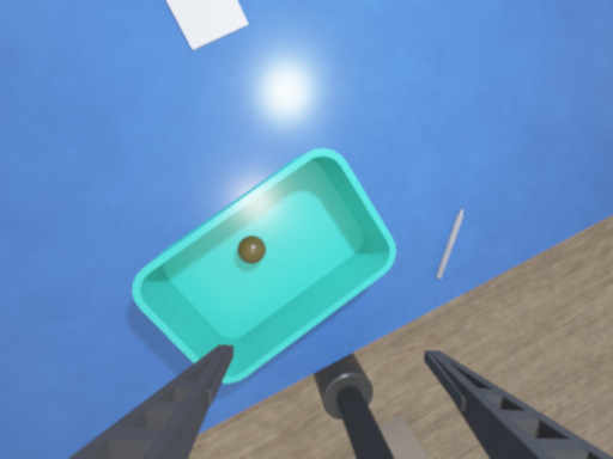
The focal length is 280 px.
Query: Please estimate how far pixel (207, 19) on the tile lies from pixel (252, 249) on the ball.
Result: Roughly 29.1 cm in a straight line.
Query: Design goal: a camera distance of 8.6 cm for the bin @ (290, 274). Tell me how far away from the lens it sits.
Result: 43.1 cm.
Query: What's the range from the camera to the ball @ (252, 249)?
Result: Roughly 37.2 cm.
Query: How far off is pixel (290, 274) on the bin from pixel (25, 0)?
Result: It comes to 45 cm.
